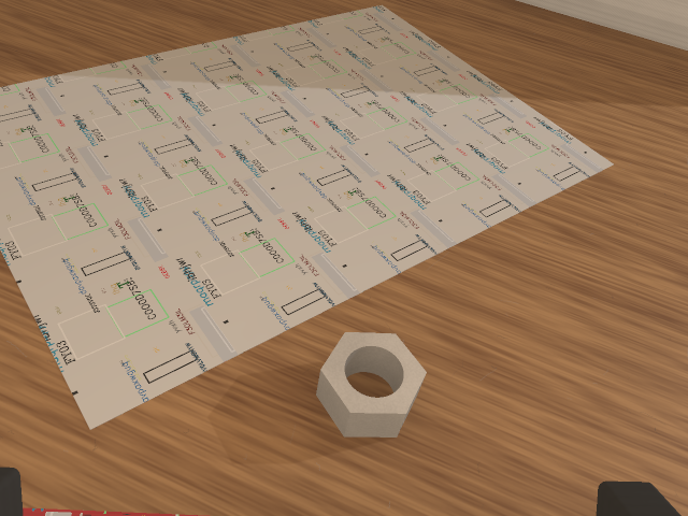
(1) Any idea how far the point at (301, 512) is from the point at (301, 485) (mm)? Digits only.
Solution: 8
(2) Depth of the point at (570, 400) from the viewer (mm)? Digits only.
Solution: 230
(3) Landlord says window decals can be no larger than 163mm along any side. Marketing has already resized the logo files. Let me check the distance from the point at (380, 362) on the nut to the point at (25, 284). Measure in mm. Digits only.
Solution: 140
